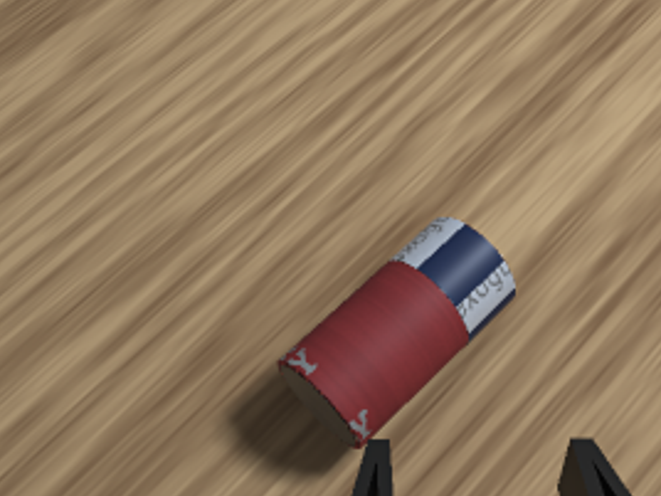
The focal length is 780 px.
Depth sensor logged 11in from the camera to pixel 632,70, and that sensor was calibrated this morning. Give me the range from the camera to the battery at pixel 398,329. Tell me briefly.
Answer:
The depth is 8in.
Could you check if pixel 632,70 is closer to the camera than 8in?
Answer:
No.
